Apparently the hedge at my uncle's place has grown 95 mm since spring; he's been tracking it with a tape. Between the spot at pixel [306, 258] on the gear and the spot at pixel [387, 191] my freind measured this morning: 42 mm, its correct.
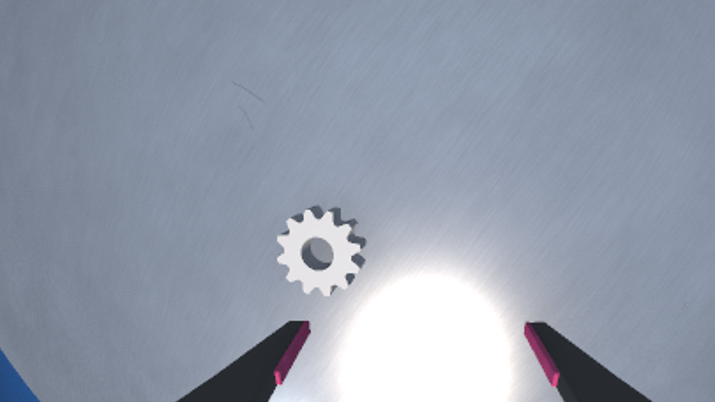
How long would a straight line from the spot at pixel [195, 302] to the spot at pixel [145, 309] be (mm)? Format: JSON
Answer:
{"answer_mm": 41}
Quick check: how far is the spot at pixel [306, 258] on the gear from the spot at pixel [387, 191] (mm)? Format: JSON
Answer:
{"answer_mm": 42}
